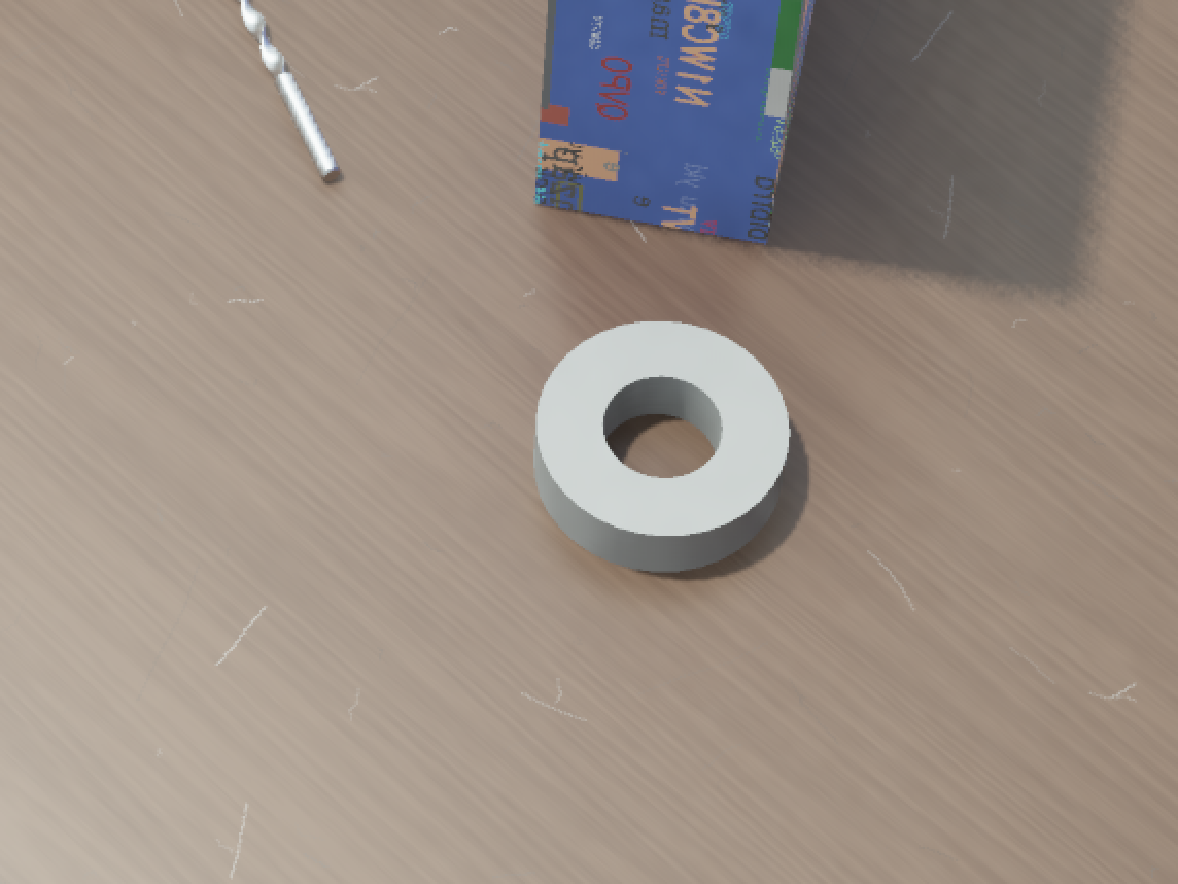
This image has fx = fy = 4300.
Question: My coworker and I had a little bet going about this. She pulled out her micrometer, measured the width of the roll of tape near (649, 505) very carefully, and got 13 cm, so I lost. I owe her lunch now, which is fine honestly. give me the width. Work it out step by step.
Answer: True size = 13.0 cm (given)
There's nothing to calculate: the width is 13.0 cm.
